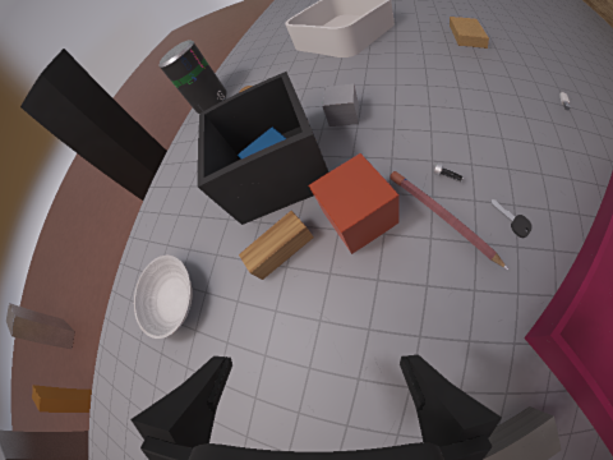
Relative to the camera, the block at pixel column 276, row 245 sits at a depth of 24 centimeters.
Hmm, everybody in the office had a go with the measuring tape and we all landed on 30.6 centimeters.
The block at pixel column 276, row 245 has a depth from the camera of 30.6 centimeters.
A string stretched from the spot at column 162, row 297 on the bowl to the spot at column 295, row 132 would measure 33.1 centimeters.
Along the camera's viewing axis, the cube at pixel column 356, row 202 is 26 centimeters out.
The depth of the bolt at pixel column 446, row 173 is 30.2 centimeters.
